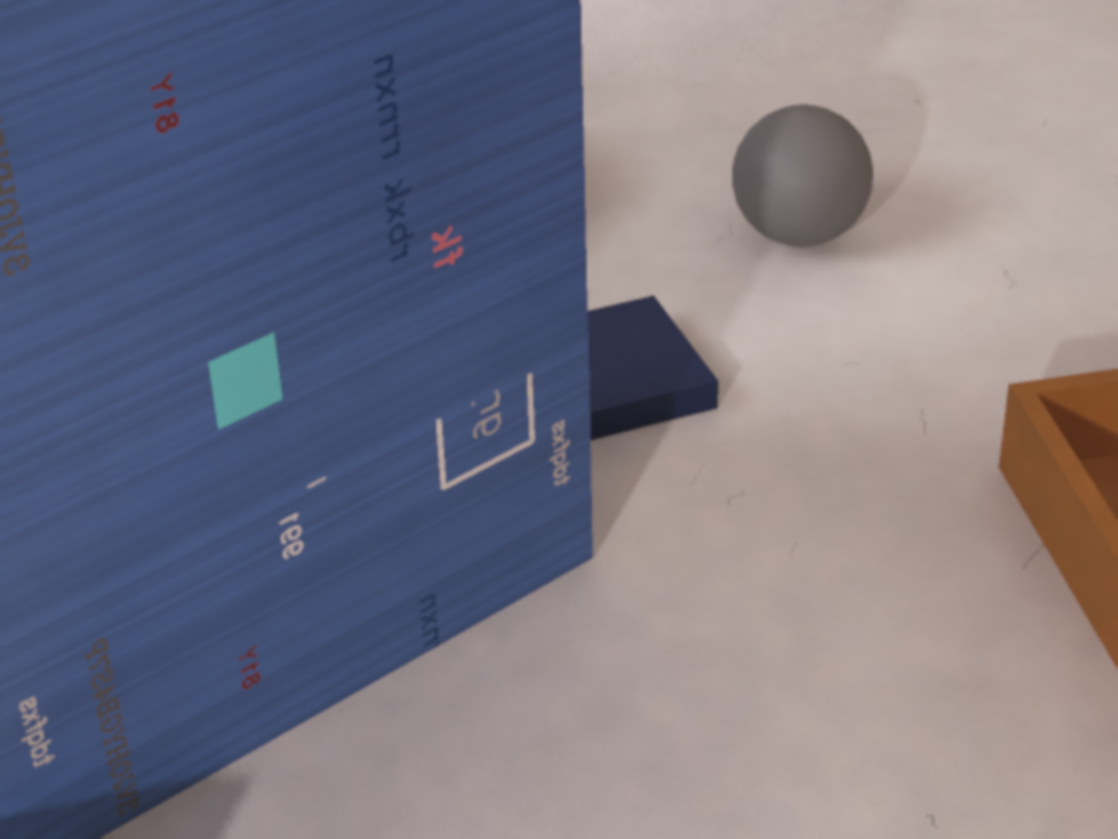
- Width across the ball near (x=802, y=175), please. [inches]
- 1.6 inches
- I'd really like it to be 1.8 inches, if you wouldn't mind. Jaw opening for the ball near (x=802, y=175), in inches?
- 1.6 inches
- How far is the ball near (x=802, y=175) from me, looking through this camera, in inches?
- 25.4 inches
